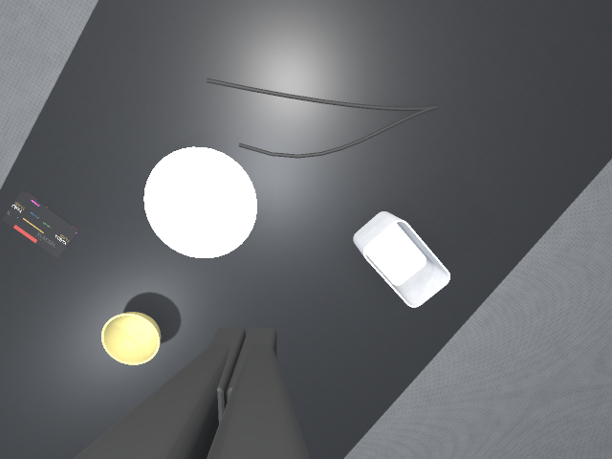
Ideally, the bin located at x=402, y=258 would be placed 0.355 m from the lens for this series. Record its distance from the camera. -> The z-distance from the camera to the bin located at x=402, y=258 is 0.429 m.
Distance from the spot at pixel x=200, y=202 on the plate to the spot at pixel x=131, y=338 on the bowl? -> The spot at pixel x=131, y=338 on the bowl and the spot at pixel x=200, y=202 on the plate are 0.234 m apart.
